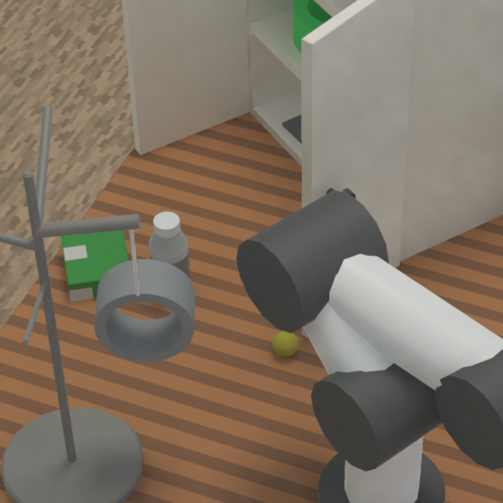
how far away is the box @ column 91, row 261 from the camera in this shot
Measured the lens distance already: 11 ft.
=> 11 ft.
